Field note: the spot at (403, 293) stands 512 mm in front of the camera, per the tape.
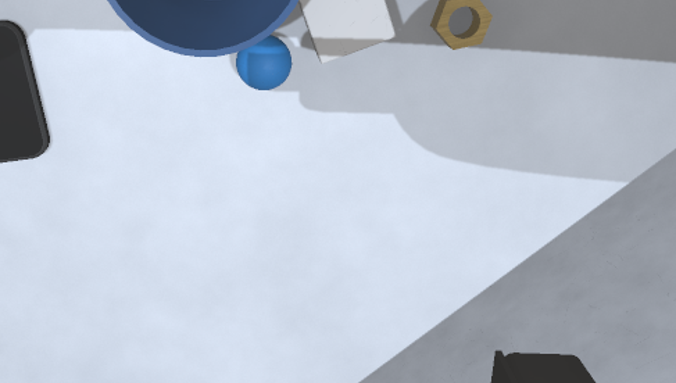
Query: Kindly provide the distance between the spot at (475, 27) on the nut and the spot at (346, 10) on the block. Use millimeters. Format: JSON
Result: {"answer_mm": 91}
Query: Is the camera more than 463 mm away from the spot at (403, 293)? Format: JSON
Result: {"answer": true}
